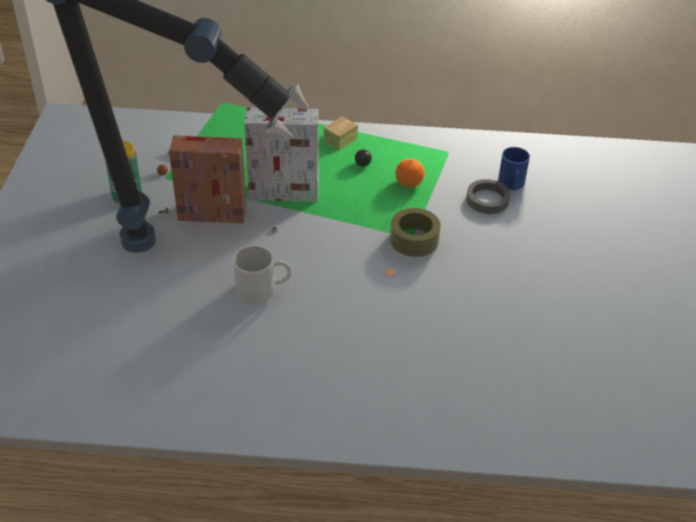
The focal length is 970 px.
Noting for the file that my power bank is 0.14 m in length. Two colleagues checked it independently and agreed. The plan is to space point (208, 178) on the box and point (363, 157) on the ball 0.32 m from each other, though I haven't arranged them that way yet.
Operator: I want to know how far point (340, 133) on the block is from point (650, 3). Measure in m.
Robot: They're about 0.92 m apart.
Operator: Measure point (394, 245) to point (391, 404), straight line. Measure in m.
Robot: Looks like 0.44 m.
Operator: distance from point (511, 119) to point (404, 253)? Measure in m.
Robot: ~0.89 m
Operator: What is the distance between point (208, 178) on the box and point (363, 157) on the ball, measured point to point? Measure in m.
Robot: Roughly 0.41 m in a straight line.
